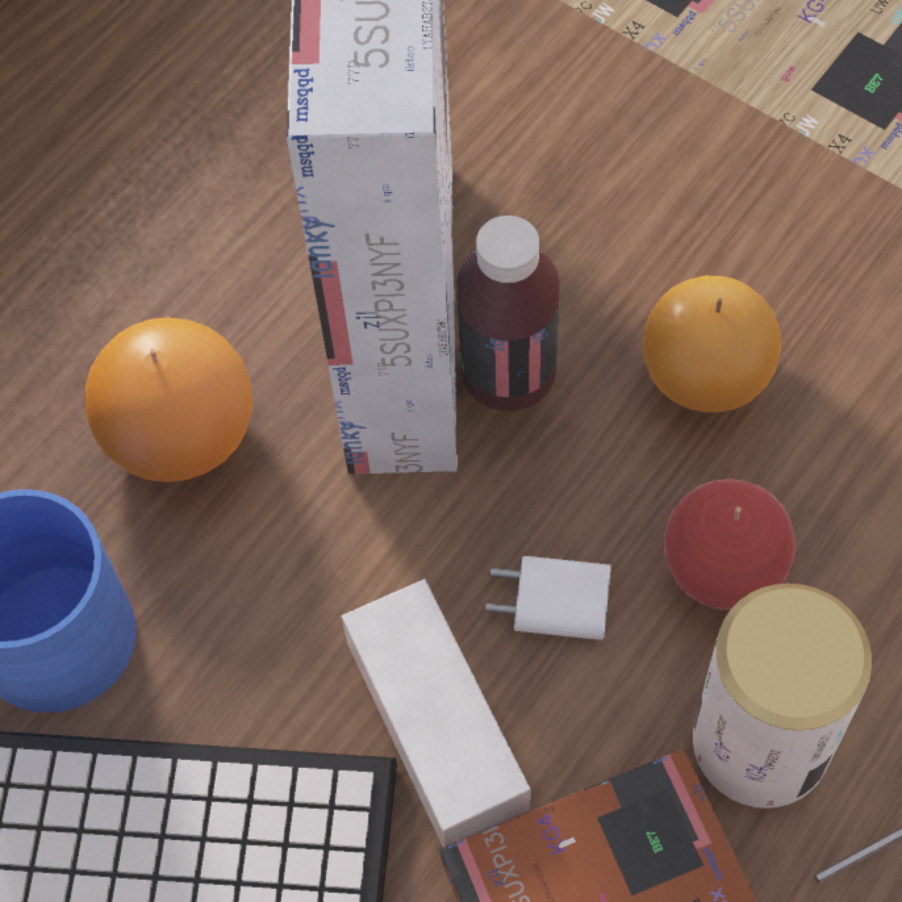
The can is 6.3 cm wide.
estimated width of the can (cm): 6.3
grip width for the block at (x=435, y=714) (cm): 4.5
